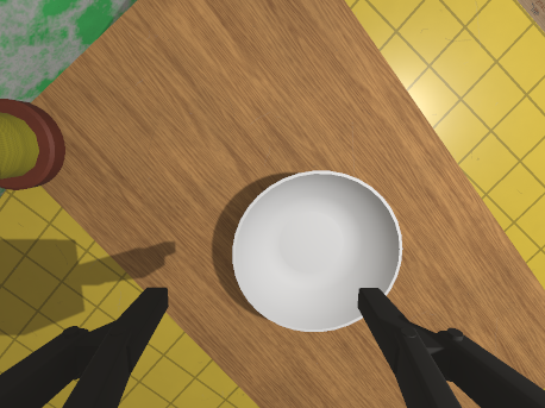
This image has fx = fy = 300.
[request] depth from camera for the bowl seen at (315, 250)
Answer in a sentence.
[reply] I'd say 346 millimetres.
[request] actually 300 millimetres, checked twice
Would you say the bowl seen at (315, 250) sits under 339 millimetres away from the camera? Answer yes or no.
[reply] Yes
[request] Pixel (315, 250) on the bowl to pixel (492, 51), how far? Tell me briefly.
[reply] Straight line: 237 millimetres.
